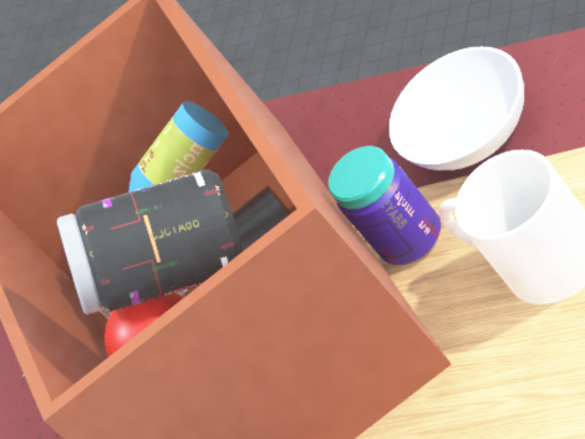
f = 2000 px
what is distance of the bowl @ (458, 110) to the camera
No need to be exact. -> 1.8 m
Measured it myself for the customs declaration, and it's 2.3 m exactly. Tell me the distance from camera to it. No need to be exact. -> 2.3 m
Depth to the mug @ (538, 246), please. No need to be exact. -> 2 m
